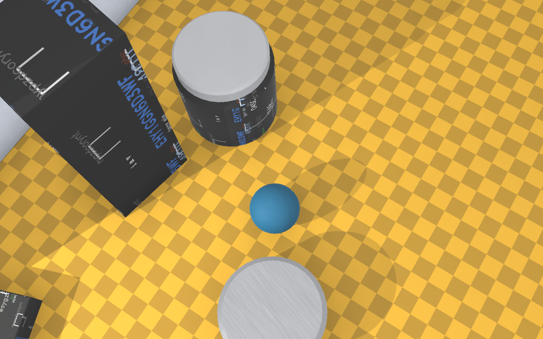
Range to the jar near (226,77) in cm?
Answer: Maybe 42.5 cm.
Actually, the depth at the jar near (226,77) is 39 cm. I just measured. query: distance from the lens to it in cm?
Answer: It's 39 cm away.
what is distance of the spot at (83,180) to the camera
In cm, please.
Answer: The camera is 46.6 cm from the spot at (83,180).
